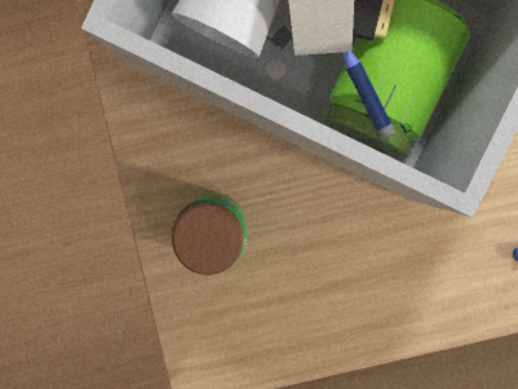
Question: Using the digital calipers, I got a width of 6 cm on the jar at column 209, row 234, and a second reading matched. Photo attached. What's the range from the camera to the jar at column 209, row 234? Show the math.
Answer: Real span: about 6.0 cm (from the question)
Edges: (172, 233), (246, 233)
Span in the image = 246 - 172 = 74 px
Focal length: about 660 px
Depth = focal length * real span / span in the image = 660 * 6.0 / 74 = 53.5 cm
